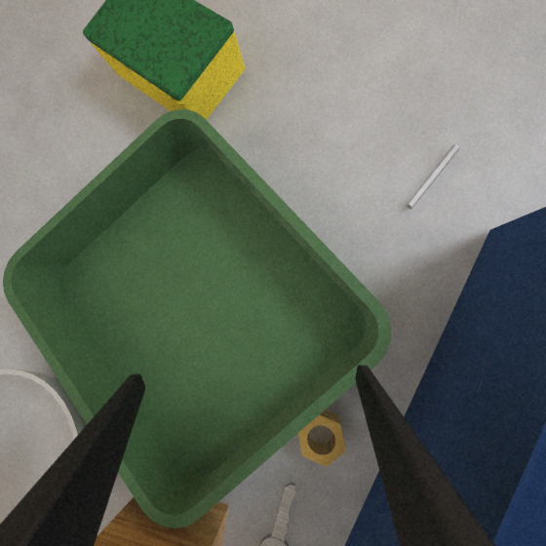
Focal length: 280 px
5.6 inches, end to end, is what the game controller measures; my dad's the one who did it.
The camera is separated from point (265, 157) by 7.9 inches.
